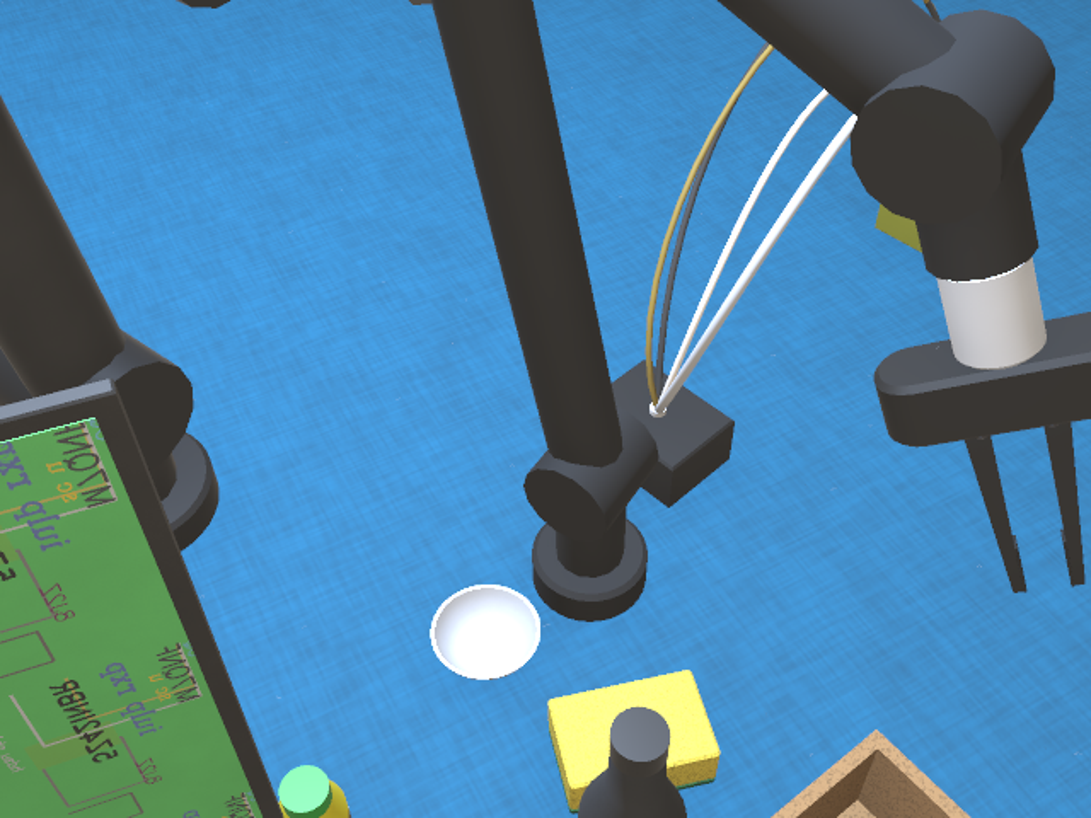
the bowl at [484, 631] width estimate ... 0.08 metres.
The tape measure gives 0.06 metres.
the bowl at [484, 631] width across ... 0.06 metres.
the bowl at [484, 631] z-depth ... 0.69 metres.
